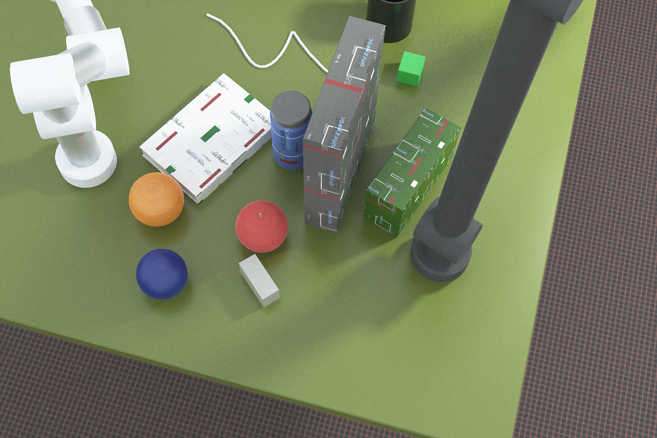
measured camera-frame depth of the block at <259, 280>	1.4 metres
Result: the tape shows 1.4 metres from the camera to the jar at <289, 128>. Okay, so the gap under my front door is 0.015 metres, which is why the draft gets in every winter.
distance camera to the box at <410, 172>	1.4 metres
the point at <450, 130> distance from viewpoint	1.4 metres
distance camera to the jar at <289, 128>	1.4 metres
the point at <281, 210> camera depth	1.4 metres
